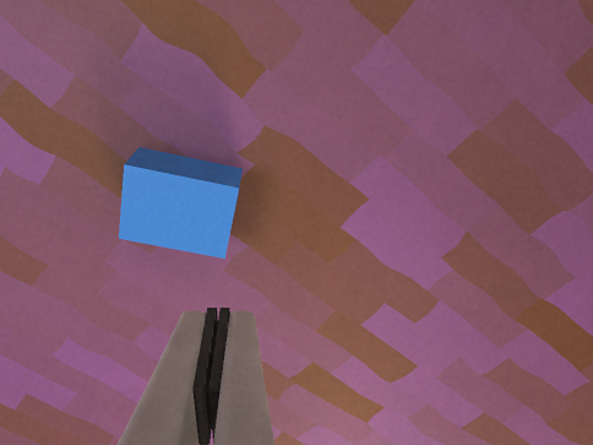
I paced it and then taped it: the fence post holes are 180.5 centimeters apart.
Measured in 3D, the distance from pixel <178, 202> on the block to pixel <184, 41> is 6.8 centimeters.
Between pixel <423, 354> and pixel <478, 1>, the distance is 18.7 centimeters.
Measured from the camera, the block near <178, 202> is 19.8 centimeters away.
